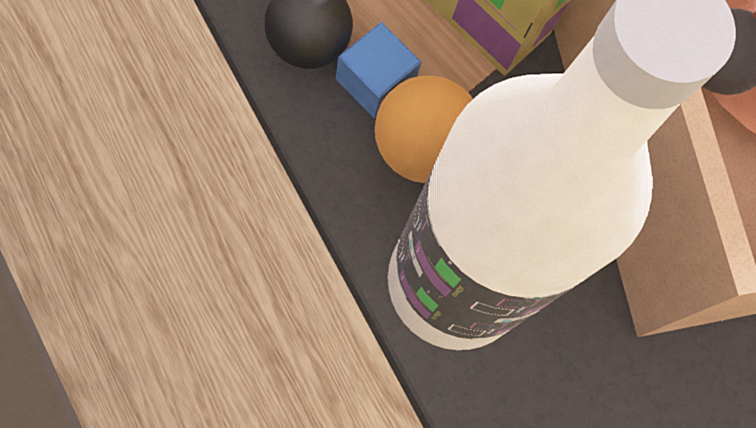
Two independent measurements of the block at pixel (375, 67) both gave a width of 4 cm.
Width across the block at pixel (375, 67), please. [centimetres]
4 cm
